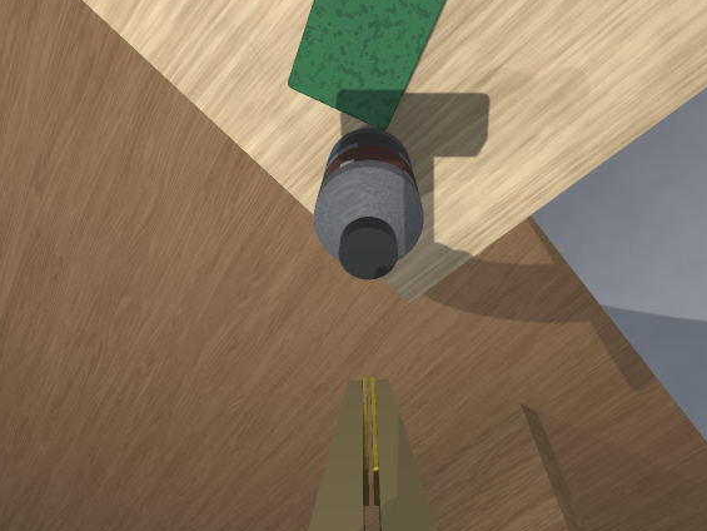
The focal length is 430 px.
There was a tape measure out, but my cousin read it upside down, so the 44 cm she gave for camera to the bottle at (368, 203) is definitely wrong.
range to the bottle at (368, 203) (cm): 23
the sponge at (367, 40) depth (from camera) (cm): 26
